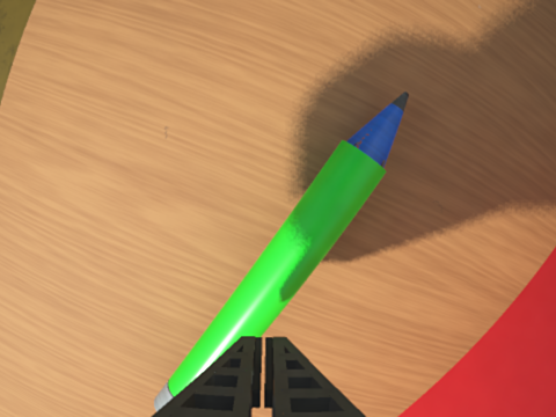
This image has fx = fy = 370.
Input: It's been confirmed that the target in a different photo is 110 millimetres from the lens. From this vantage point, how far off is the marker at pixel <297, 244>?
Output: 108 millimetres
